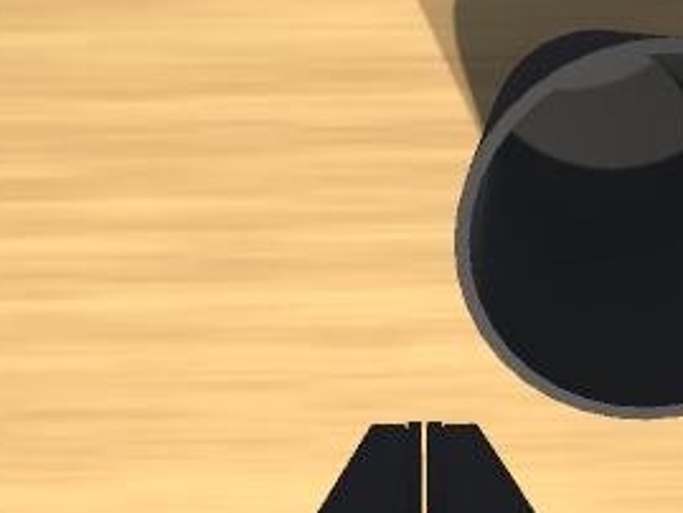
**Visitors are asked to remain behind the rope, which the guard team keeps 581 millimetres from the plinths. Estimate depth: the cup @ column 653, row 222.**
264 millimetres.

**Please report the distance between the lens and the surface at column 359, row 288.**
291 millimetres.

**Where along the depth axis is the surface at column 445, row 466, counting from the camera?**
122 millimetres.

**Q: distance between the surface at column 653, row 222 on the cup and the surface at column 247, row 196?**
114 millimetres.

